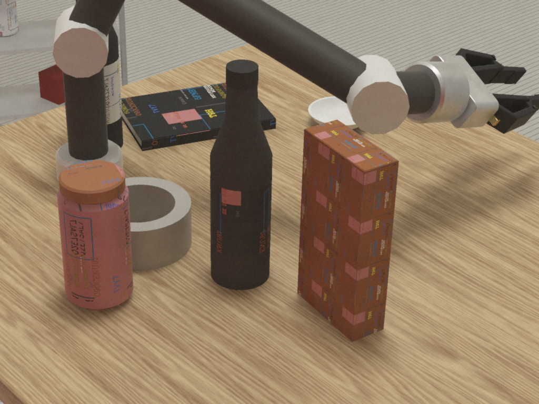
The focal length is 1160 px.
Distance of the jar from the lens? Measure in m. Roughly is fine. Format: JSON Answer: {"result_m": 1.07}
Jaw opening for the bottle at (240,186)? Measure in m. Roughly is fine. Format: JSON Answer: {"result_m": 0.06}
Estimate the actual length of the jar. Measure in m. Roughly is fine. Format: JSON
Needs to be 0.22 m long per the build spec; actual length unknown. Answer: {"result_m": 0.15}
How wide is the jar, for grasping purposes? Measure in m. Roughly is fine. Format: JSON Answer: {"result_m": 0.06}
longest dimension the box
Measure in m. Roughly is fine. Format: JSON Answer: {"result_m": 0.2}
